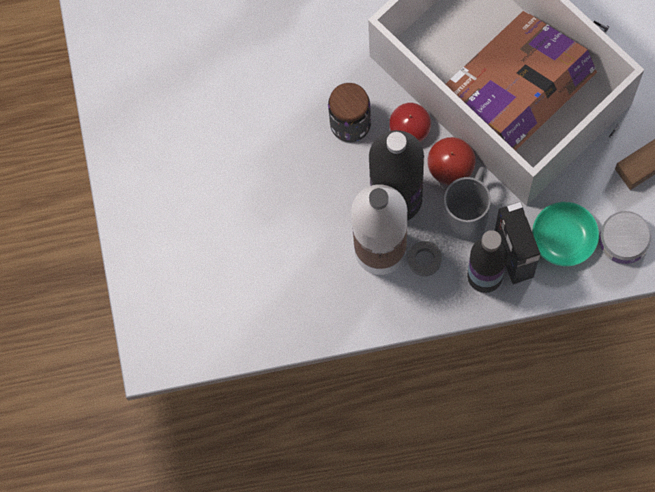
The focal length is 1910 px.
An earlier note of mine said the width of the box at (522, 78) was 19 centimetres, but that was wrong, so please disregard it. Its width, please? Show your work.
Depth: about 318.9 cm
Edge pixels: (480, 117), (565, 36)
Apparent size = sqrt((565 - 480)^2 + (117 - 36)^2) = 117 px
Real size = depth * apparent size / focal length = 318.9 * 117 / 1910 = 19.5 cm
